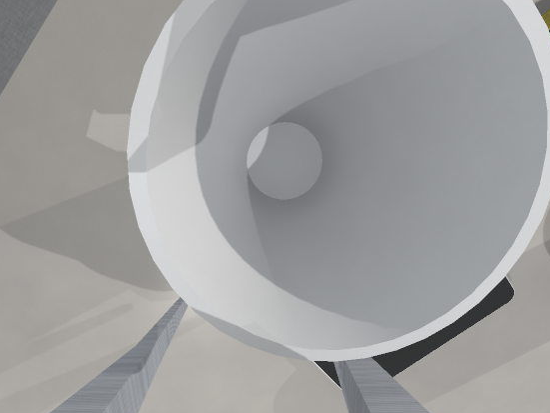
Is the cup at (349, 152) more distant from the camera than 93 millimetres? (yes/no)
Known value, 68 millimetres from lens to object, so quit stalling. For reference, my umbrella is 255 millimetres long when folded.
No
